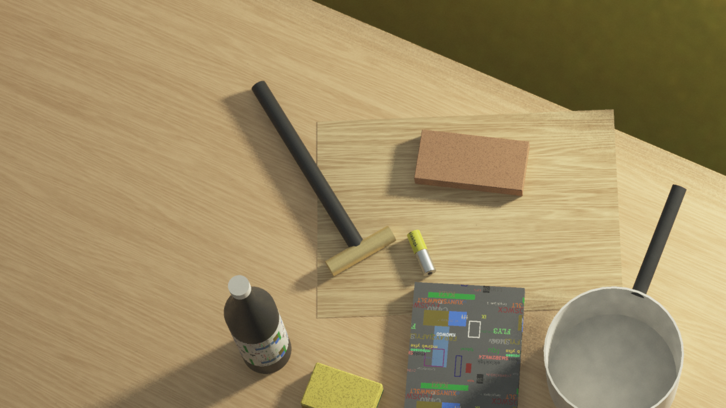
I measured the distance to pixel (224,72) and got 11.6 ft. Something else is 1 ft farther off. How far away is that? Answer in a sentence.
That would be 12.6 ft.
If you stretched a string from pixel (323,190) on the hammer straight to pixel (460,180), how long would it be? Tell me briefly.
0.7 ft
